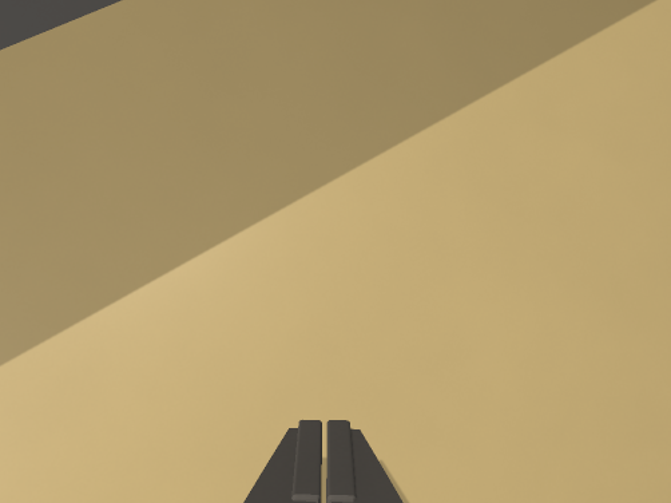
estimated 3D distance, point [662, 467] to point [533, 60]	5.2 in.
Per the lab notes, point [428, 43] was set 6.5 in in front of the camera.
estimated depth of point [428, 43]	6.5 in.
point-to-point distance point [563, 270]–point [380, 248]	2.2 in.
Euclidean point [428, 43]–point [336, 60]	1.2 in.
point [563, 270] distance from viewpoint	6.4 in.
